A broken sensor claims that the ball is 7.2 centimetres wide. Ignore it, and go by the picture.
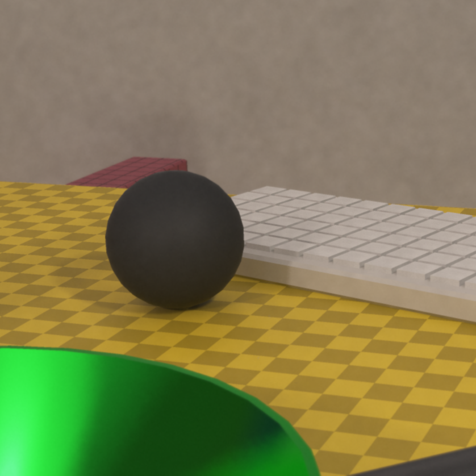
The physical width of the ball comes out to 6.5 centimetres.
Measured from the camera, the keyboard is 59.7 centimetres away.
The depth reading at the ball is 56.6 centimetres.
